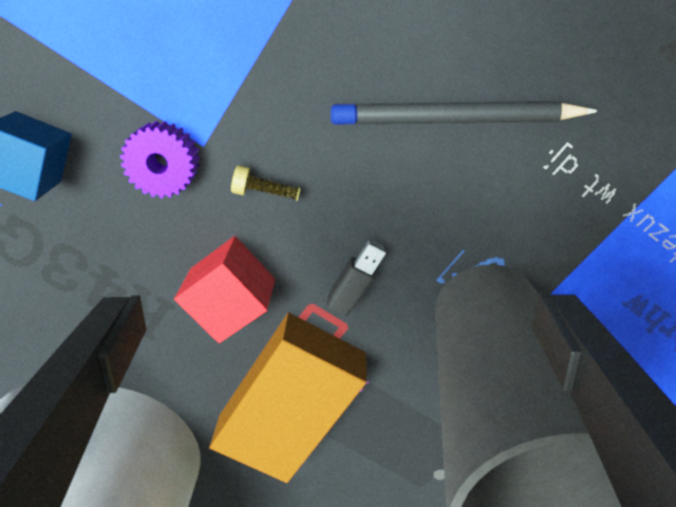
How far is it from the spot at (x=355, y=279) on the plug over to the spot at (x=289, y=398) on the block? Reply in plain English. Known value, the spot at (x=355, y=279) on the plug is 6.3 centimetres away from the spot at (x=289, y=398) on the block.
The segment joining the spot at (x=355, y=279) on the plug and the spot at (x=289, y=398) on the block has a length of 6.3 centimetres.
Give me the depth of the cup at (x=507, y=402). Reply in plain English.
In camera coordinates, the cup at (x=507, y=402) has a depth of 17.1 centimetres.
